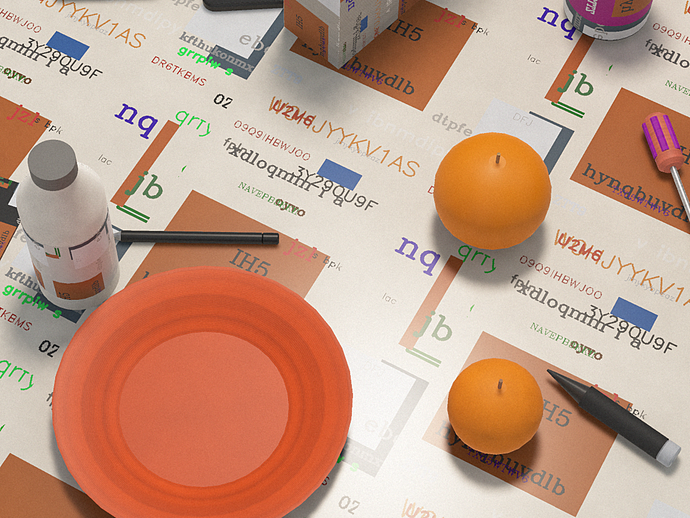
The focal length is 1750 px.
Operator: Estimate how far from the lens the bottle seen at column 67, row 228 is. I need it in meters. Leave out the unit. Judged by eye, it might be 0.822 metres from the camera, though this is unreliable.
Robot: 1.115
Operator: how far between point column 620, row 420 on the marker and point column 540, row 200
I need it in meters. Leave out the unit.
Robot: 0.158
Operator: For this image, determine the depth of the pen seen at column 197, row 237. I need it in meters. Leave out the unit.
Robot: 1.227
